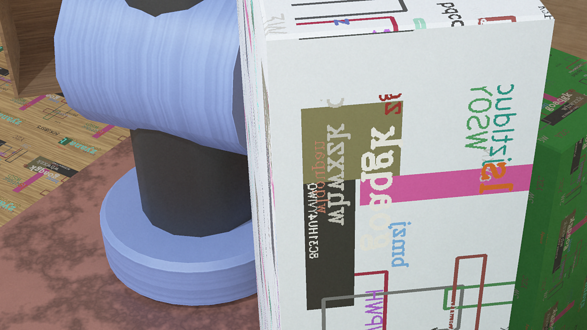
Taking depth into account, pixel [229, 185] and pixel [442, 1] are 0.36 m apart.
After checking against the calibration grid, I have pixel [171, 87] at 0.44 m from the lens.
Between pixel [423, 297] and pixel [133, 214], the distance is 0.34 m.
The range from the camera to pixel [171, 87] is 0.44 m.
